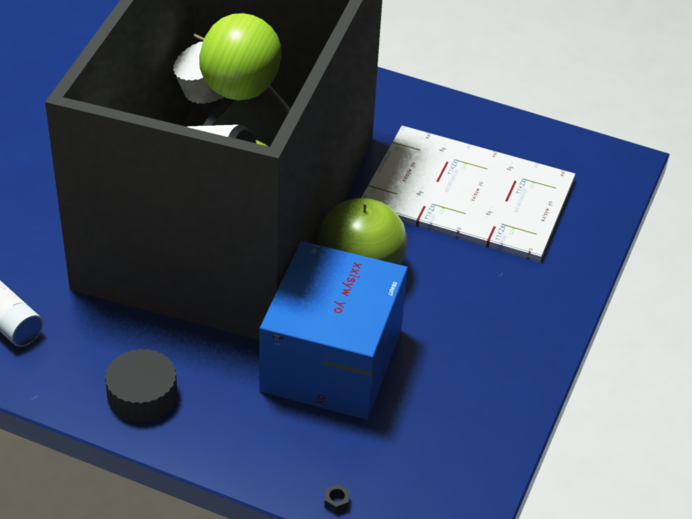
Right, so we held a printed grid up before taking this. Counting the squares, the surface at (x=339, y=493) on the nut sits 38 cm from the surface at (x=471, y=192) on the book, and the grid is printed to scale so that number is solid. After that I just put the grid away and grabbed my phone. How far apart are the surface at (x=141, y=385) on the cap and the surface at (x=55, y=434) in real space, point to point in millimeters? Around 82 mm
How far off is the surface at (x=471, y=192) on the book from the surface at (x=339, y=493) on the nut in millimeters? 380 mm
